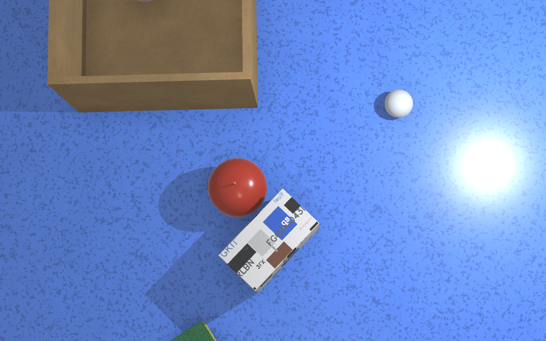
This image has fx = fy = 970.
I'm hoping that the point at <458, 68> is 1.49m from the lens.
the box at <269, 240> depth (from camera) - 1.29m
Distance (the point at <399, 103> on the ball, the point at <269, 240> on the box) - 0.27m
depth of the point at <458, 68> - 1.4m
